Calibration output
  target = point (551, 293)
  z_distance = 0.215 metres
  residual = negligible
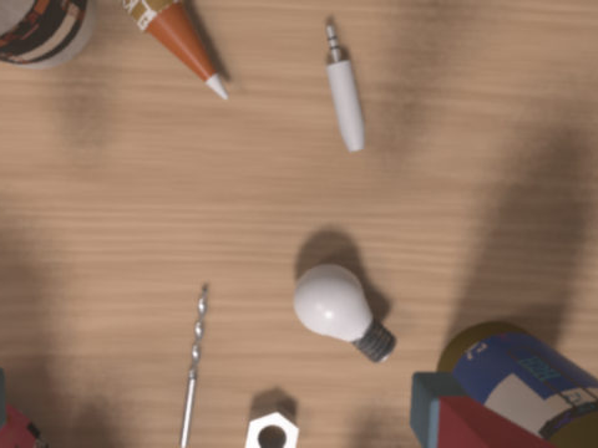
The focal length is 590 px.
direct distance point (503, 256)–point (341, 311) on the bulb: 0.066 metres.
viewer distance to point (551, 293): 0.215 metres.
